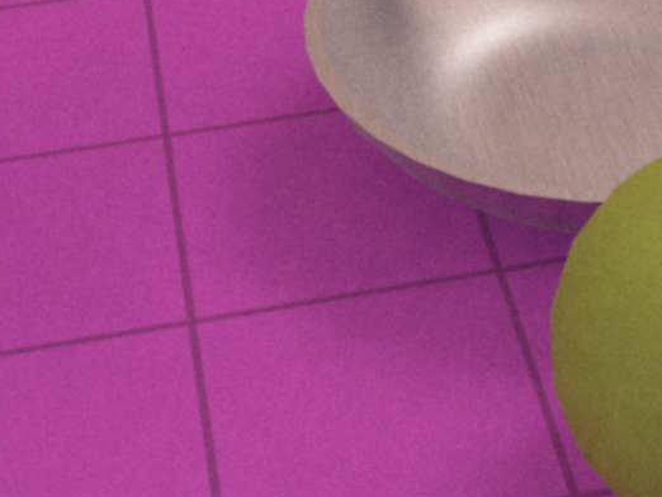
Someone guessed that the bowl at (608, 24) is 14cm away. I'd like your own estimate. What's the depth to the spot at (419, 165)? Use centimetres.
33 cm
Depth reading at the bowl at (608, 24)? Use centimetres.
40.3 cm
